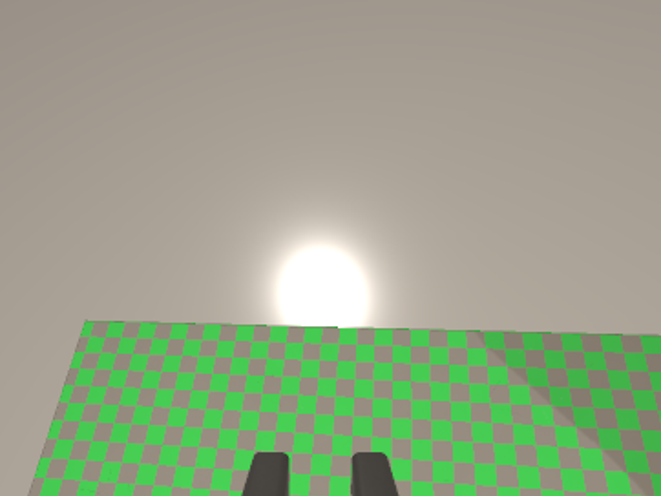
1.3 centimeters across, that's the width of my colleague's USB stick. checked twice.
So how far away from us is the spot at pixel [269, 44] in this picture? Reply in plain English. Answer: Along the camera's viewing axis, the spot at pixel [269, 44] is 202.8 centimeters out.
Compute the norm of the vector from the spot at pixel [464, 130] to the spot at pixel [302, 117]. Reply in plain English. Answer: The distance from the spot at pixel [464, 130] to the spot at pixel [302, 117] is 52.4 centimeters.
